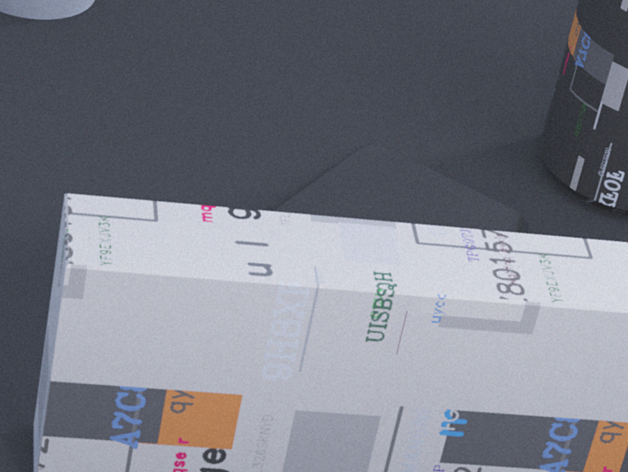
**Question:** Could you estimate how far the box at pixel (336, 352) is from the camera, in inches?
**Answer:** The camera depth at the box at pixel (336, 352) is 26.6 inches.

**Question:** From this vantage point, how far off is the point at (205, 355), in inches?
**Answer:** Seen from the camera, the point at (205, 355) lies at a depth of 26.5 inches.

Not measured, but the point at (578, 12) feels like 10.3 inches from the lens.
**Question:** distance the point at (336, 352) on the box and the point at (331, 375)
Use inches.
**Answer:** The distance from the point at (336, 352) on the box to the point at (331, 375) is 0.3 inches.

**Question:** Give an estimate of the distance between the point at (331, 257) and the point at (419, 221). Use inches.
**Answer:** From the point at (331, 257) to the point at (419, 221) it is 7.1 inches.

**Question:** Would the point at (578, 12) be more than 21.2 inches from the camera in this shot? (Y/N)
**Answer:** Y.

